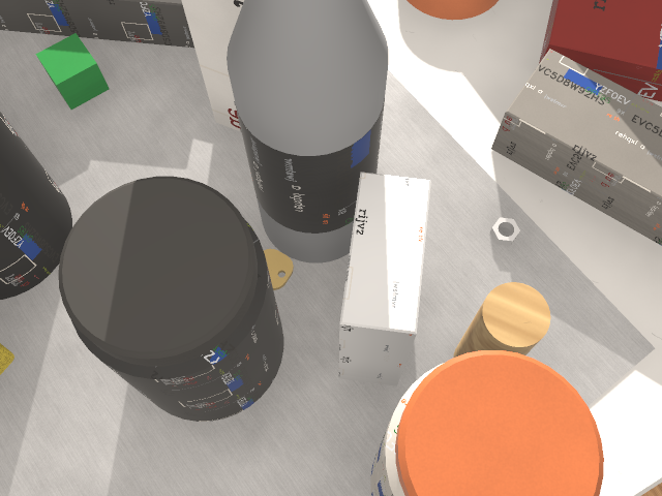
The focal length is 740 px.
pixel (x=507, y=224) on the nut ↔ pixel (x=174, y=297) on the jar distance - 0.204 m
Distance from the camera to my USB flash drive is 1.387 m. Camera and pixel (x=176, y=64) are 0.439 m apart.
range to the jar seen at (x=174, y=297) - 0.257 m
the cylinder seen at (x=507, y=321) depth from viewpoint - 0.296 m
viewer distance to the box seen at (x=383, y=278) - 0.285 m
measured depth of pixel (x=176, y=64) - 0.439 m
